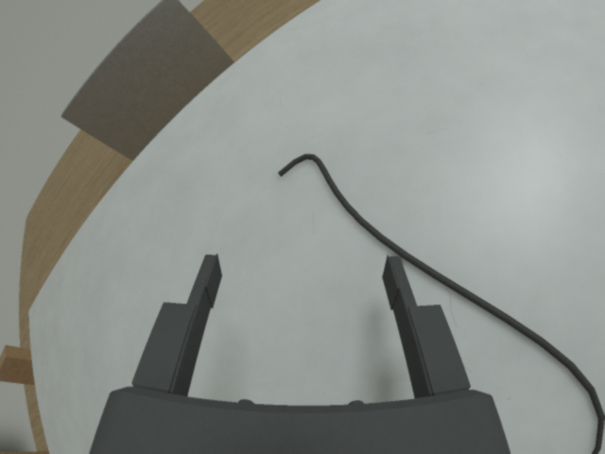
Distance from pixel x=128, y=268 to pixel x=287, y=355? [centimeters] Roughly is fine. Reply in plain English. ~25 cm
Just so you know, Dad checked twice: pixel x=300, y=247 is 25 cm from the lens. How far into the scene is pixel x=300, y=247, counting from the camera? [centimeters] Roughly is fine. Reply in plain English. It's 25 cm away.
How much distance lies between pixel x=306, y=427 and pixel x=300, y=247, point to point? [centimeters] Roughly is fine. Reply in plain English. 18 cm
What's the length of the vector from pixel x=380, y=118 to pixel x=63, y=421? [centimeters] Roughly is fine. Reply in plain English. I get 66 cm.
